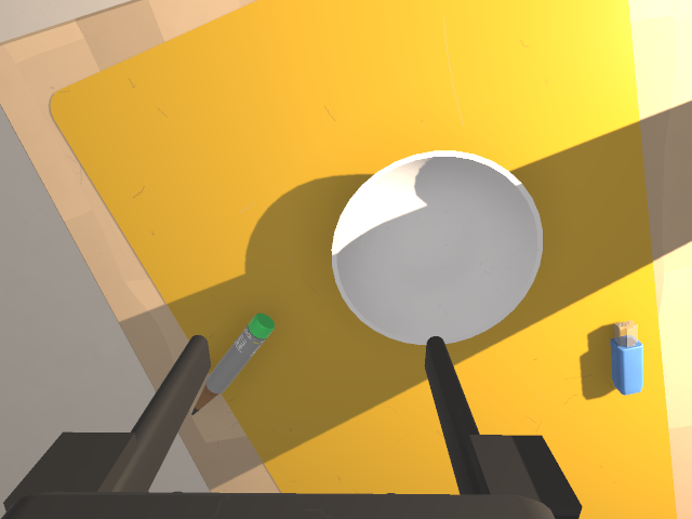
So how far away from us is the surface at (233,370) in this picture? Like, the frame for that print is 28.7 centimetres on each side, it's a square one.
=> 29.2 centimetres
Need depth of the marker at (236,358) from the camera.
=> 28.8 centimetres
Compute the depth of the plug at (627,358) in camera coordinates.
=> 28.3 centimetres
